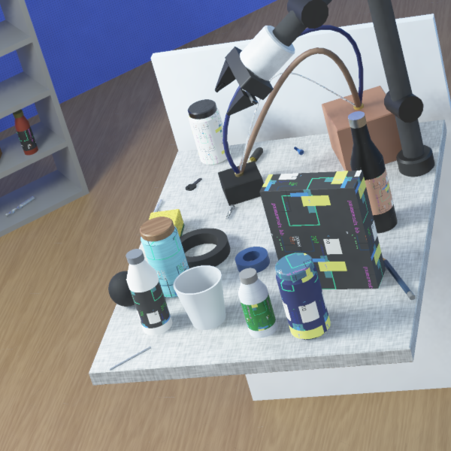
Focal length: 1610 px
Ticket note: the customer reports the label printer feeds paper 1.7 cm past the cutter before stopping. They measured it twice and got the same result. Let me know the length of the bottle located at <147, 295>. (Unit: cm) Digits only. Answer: 16
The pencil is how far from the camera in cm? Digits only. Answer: 277
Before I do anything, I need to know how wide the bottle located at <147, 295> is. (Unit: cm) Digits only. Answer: 5
